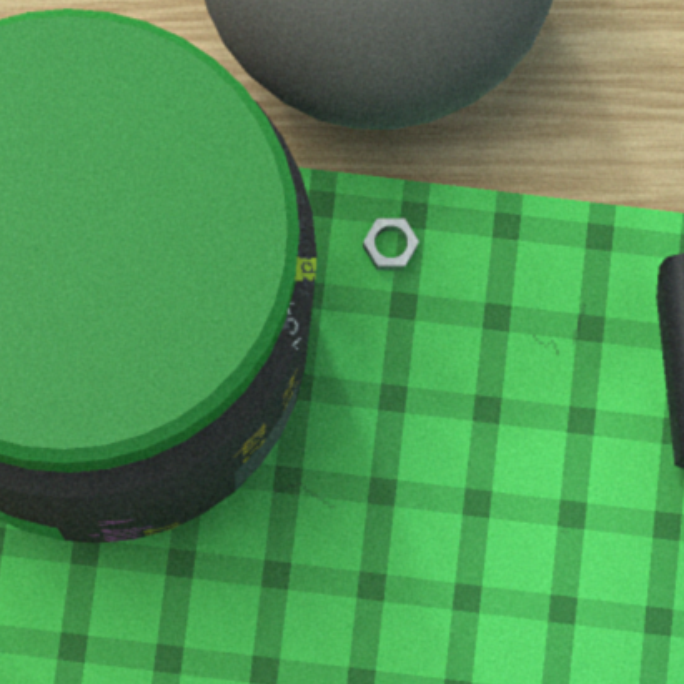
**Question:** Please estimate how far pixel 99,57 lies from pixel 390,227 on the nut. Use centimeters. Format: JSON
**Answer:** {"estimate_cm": 10.7}

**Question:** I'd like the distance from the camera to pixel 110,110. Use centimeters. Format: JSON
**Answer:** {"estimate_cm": 42.2}

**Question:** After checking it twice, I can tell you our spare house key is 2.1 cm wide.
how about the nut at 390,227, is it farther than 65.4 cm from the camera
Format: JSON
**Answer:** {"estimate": false}

